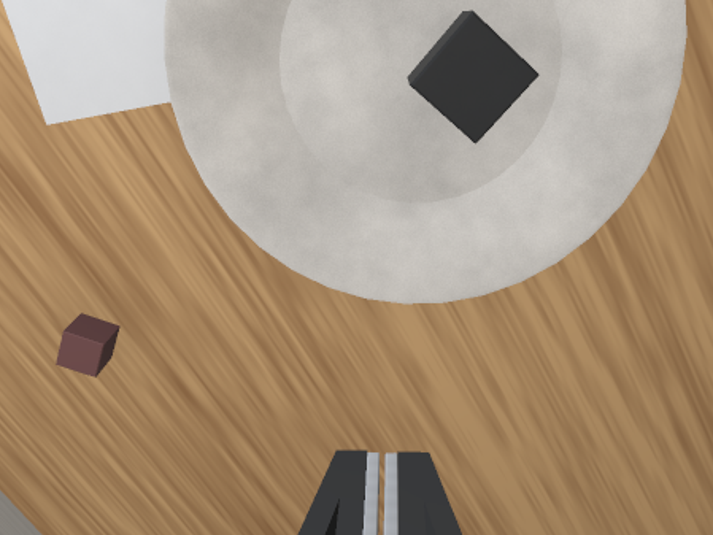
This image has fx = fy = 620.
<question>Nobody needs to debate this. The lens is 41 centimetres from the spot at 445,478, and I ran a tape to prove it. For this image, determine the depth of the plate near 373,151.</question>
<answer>roughly 32.7 centimetres</answer>
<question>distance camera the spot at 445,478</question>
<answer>41 centimetres</answer>
